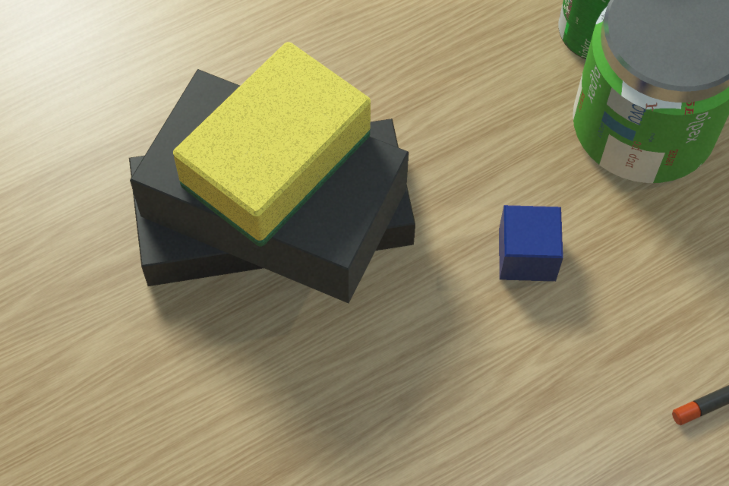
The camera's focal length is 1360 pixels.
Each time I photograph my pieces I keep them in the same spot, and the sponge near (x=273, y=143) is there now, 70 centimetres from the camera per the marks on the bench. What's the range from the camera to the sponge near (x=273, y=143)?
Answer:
70 centimetres
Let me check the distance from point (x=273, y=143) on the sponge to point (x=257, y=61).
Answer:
roughly 16.5 centimetres
